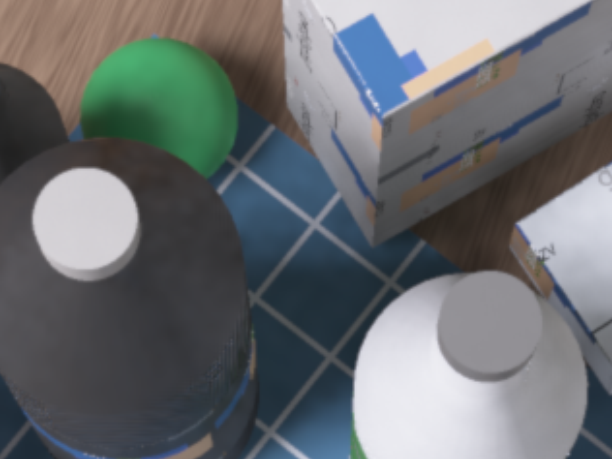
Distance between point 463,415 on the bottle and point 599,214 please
Around 22.8 cm.
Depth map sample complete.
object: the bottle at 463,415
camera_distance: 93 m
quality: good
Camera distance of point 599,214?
The camera is 113.9 cm from point 599,214.
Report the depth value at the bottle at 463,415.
That 93 m doesn't fit this picture. I'd estimate 92.9 cm.
